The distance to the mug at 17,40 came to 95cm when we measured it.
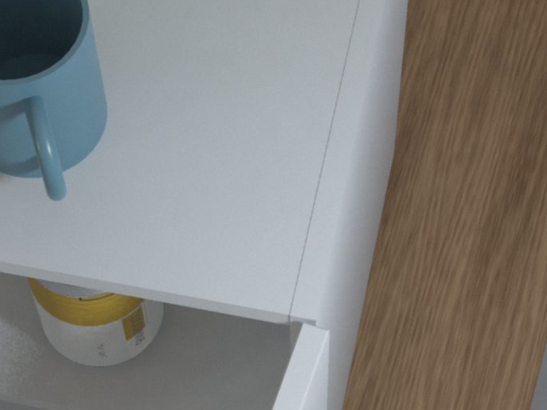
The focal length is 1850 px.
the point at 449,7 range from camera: 145cm.
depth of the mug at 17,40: 95cm.
